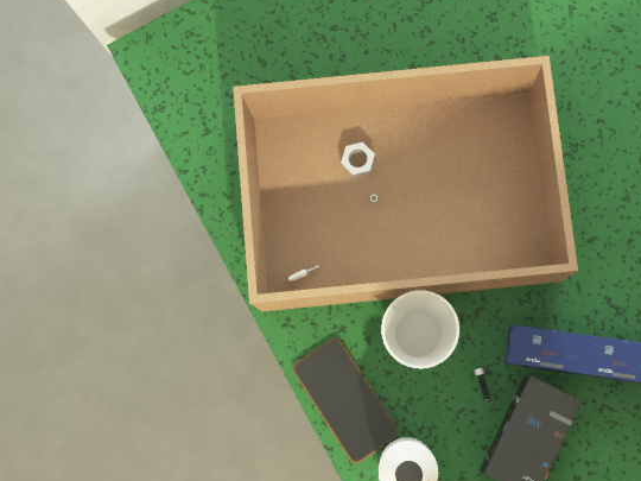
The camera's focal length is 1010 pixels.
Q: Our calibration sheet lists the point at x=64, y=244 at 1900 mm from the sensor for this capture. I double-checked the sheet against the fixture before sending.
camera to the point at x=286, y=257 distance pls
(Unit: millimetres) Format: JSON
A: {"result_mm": 1264}
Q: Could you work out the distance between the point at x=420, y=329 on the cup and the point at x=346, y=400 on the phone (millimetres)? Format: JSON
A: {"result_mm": 125}
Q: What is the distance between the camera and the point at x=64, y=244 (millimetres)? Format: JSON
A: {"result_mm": 1900}
